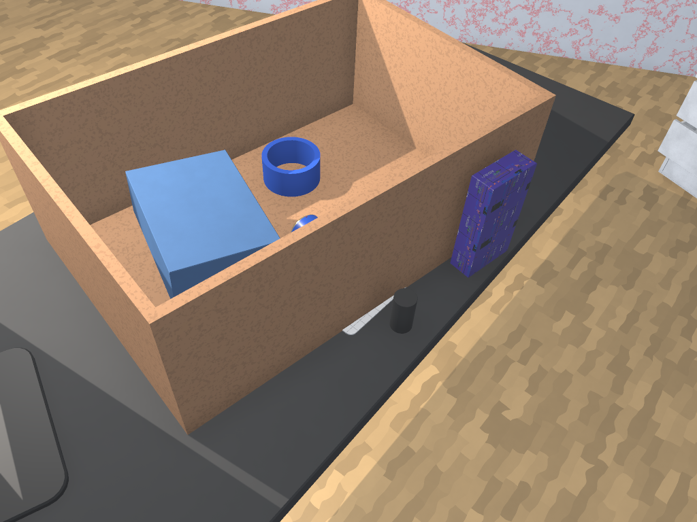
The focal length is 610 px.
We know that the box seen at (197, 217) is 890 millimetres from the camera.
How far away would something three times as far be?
2670 millimetres.
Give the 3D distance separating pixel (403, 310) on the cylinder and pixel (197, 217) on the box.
329 millimetres.
